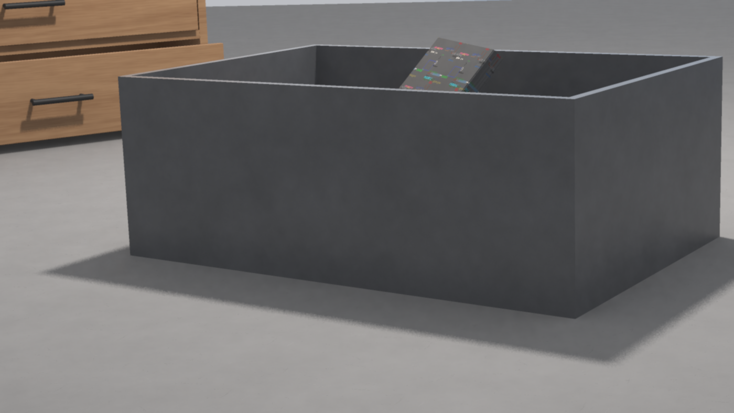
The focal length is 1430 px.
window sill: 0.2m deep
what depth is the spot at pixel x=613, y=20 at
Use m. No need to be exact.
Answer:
4.9m
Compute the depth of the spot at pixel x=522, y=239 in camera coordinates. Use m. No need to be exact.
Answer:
1.4m
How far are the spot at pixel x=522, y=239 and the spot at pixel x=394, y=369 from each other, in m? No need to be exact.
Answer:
0.2m
